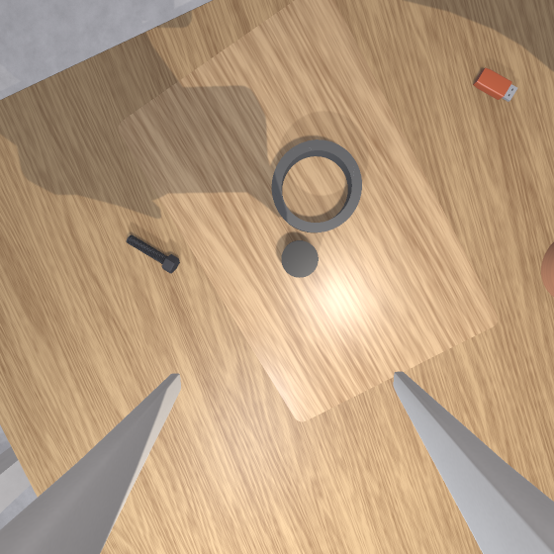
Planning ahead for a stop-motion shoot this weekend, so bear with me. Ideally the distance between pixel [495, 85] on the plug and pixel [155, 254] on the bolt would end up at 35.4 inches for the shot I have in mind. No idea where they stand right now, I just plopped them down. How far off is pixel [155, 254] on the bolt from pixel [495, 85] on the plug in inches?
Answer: 16.3 inches
